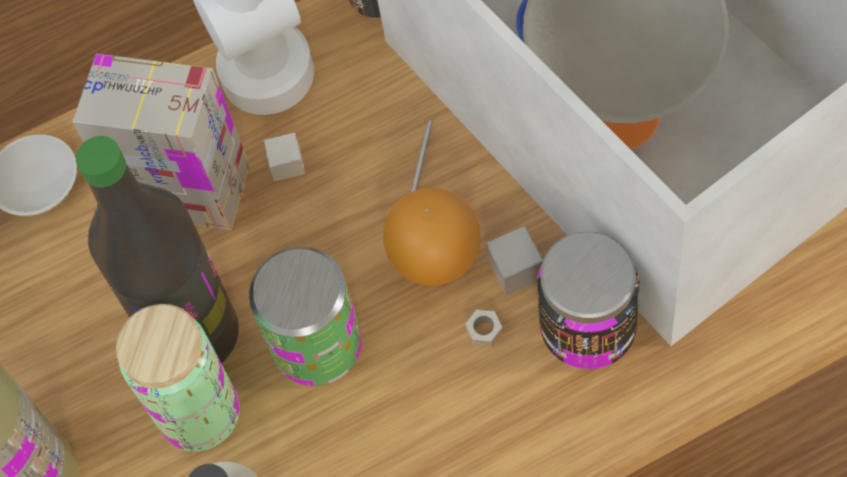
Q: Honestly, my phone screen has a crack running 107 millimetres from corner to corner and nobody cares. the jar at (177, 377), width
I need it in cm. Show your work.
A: Distance ≈ 116.1 cm
Endpoints: (139, 401), (215, 355)
Span in pixels = √((215 − 139)² + (401 − 355)²) = 89 px
Focal length ≈ 1600 px
Real span = distance × span in pixels / focal length = 116.1 × 89 / 1600 = 6.5 cm
